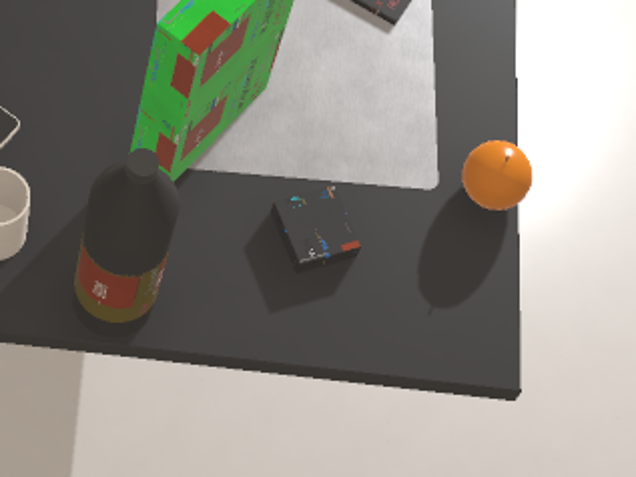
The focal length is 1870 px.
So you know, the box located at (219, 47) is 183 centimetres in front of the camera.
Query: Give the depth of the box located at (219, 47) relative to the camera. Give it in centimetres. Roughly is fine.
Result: 183 centimetres
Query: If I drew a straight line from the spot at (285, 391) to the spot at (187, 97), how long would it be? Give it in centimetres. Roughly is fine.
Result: 92 centimetres
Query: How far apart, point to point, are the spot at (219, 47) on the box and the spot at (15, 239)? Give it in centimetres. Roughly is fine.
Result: 31 centimetres
